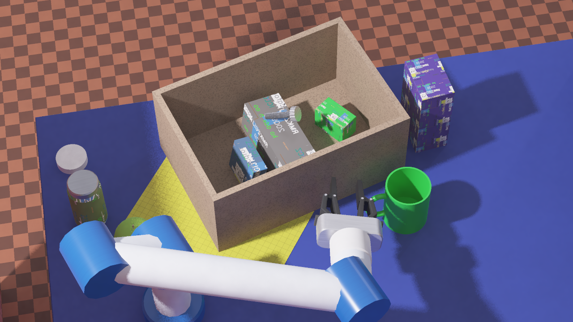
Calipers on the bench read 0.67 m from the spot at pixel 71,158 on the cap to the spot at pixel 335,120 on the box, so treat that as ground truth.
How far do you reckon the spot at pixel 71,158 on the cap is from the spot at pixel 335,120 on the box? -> 0.67 m, as you mentioned.
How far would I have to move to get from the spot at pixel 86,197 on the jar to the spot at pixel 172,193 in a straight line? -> 0.26 m
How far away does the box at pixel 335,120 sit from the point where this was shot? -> That's 3.34 m.
